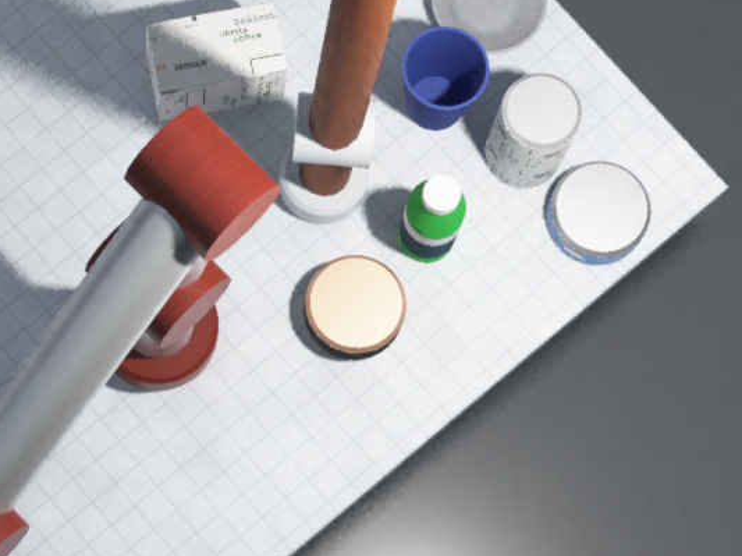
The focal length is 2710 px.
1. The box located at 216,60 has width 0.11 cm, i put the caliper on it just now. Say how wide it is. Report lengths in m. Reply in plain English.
Roughly 0.11 meters. The 0.11 cm figure must have the wrong number or unit.
